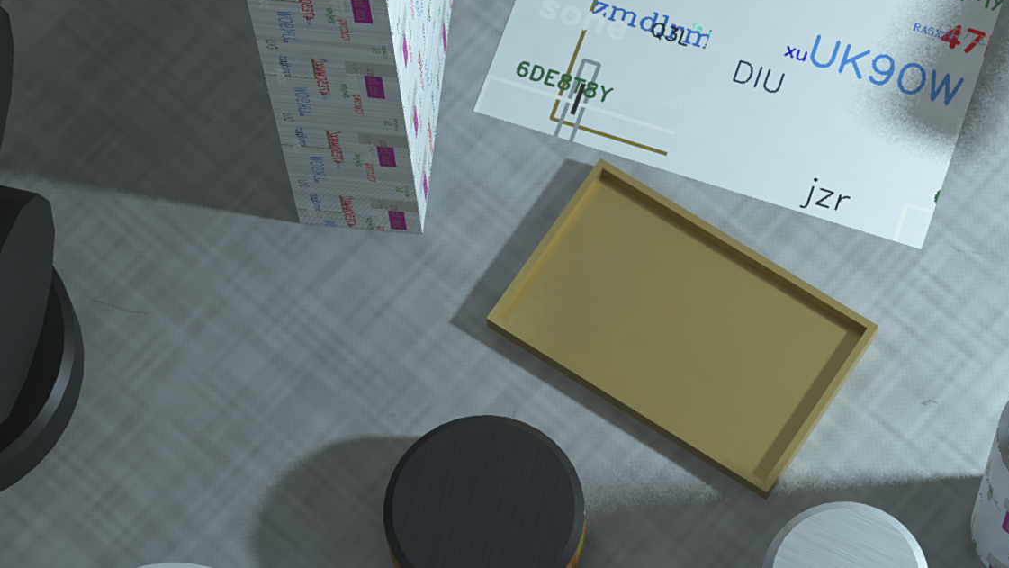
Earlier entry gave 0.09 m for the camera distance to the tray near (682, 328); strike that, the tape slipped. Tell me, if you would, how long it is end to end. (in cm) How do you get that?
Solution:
Depth ≈ 156.5 cm
Endpoints: (542, 239), (823, 413)
Size in the image = √((823 − 542)² + (413 − 239)²) = 331 px
Focal length ≈ 3600 px
True size = depth × size in the image ÷ focal length = 156.5 × 331 ÷ 3600 = 14.4 cm
